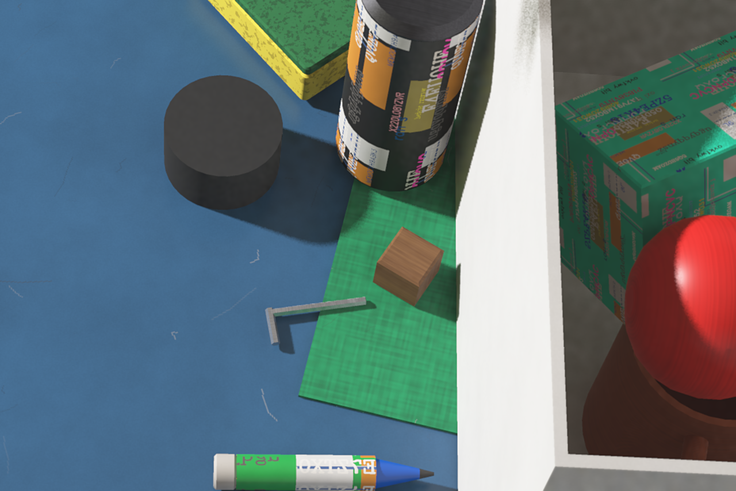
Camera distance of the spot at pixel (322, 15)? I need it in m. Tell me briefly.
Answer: Approximately 0.884 m.
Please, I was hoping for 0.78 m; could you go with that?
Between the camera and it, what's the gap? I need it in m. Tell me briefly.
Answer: 0.884 m, roughly.
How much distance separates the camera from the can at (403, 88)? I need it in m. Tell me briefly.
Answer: Looks like 0.793 m.
